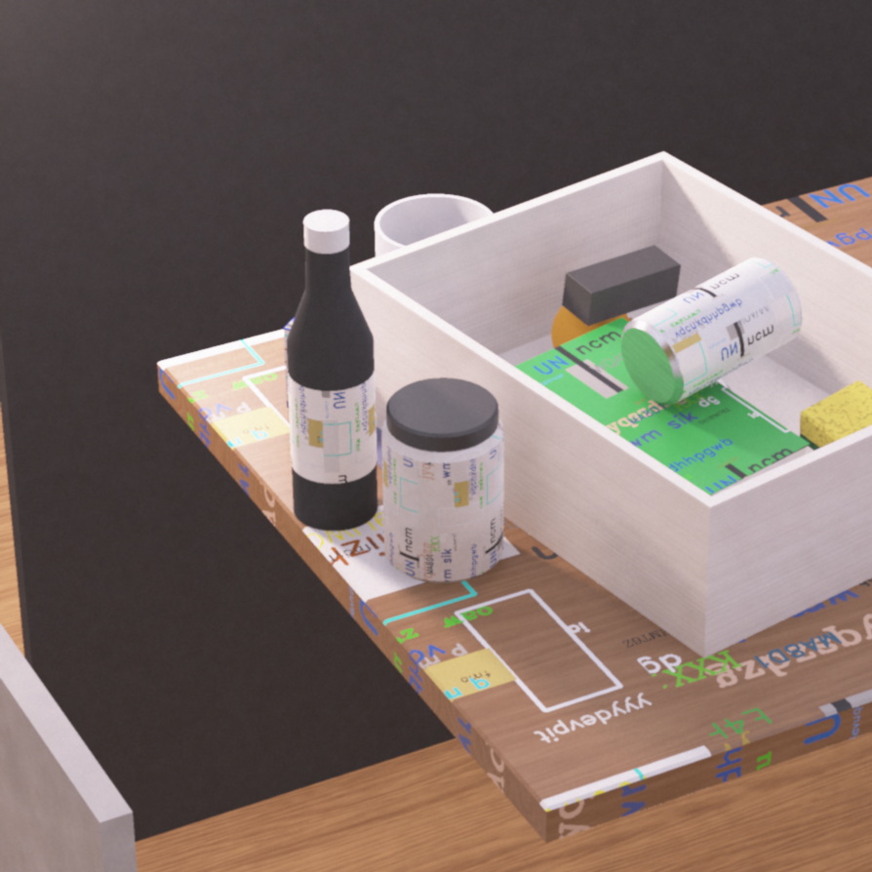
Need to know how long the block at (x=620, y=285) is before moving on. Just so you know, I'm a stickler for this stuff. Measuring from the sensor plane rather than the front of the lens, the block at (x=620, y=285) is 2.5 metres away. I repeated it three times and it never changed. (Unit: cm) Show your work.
Distance from the camera ≈ 250.0 cm (your figure)
Edges: (562, 304), (680, 266)
Size in pixels = sqrt((680 - 562)^2 + (304 - 266)^2) = 124 px
Focal length ≈ 3300 px
True size = distance from the camera * size in pixels / focal length = 250.0 * 124 / 3300 = 9.4 cm
